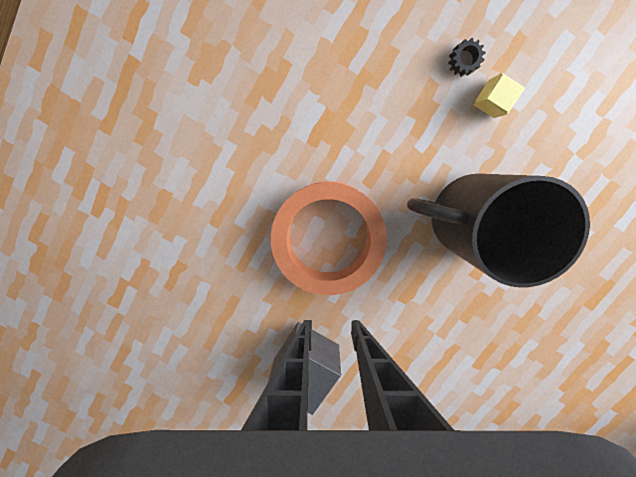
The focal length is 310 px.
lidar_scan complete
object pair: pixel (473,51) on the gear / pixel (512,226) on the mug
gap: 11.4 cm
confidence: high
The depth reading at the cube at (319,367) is 20 cm.
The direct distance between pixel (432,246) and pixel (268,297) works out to 12.5 cm.
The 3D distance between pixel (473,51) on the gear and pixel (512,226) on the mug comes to 11.4 cm.
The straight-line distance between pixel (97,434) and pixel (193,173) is 24.2 cm.
